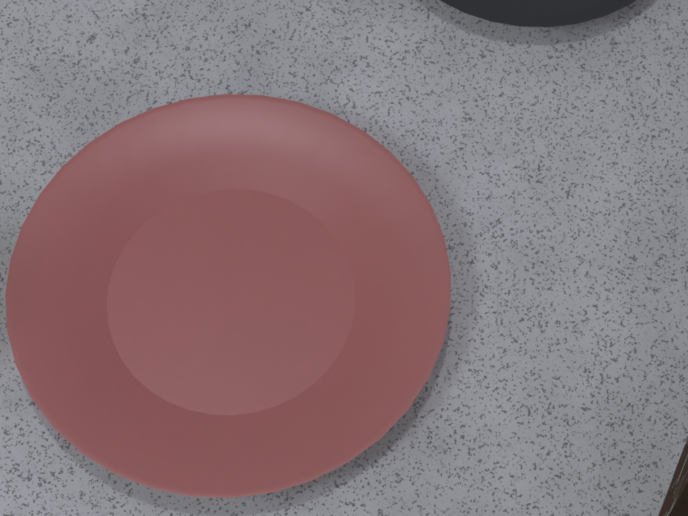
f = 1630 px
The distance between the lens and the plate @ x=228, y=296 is 73 cm.
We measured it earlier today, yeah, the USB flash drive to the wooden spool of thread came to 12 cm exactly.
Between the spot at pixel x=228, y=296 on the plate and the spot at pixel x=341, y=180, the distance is 7 cm.
